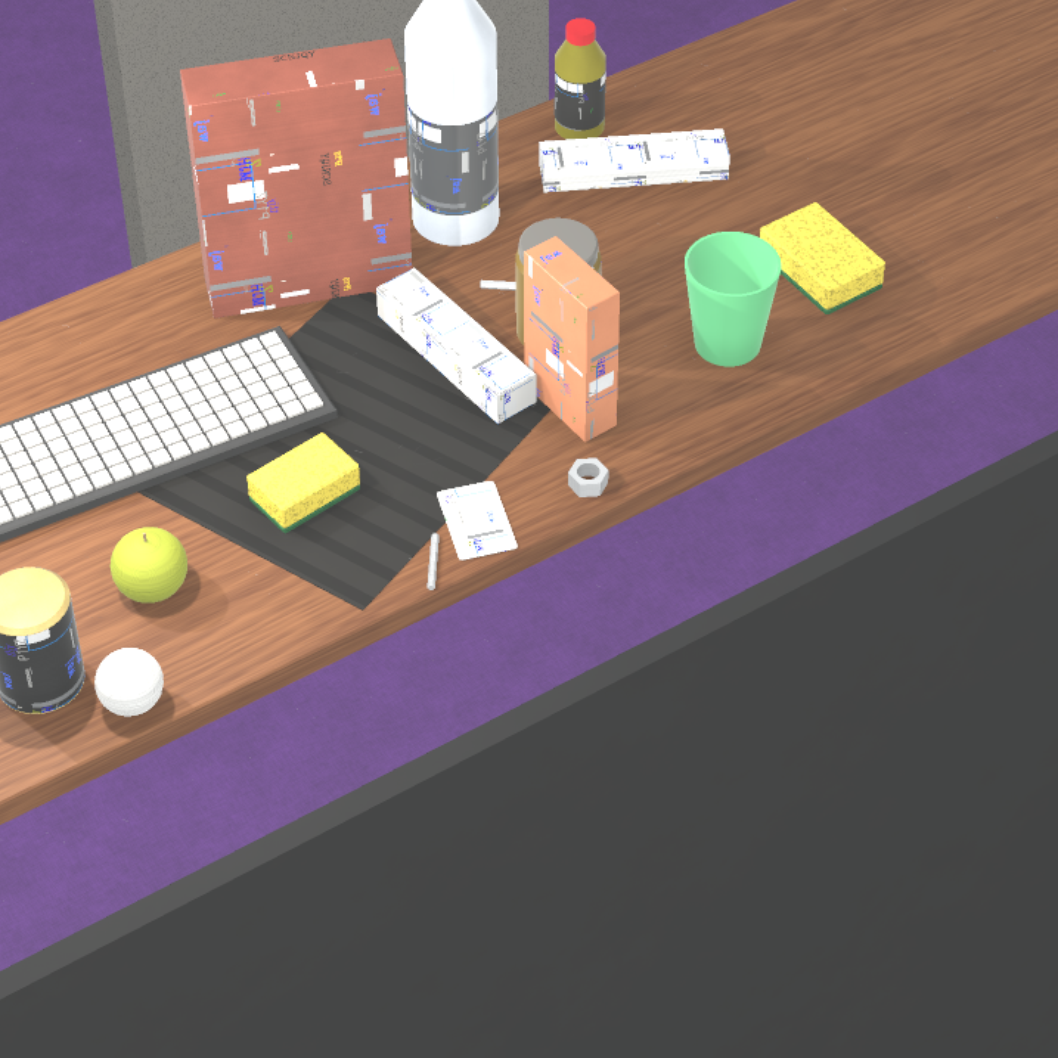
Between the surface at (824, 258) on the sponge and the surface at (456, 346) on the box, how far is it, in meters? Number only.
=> 0.38
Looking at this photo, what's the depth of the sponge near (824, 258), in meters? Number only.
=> 2.61
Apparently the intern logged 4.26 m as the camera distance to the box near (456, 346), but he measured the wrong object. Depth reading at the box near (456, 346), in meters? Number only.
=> 2.51
